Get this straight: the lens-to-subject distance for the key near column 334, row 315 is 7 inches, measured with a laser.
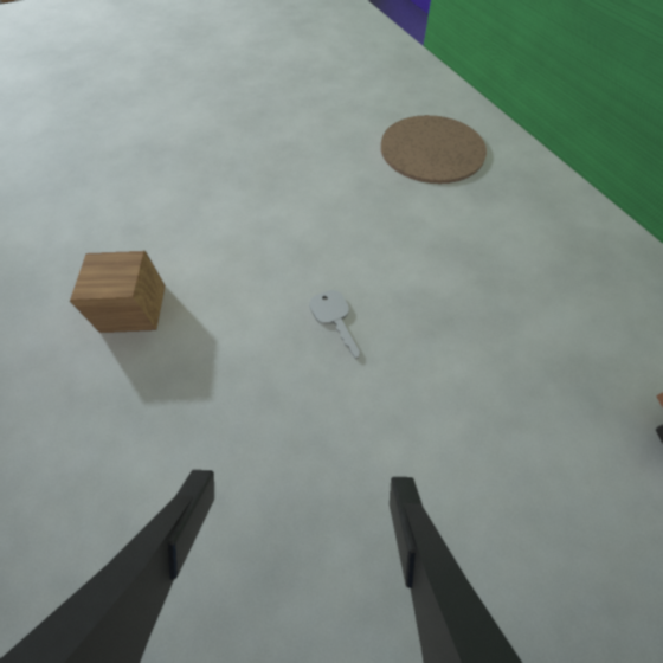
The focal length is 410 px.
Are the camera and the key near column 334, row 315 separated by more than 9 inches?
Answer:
no
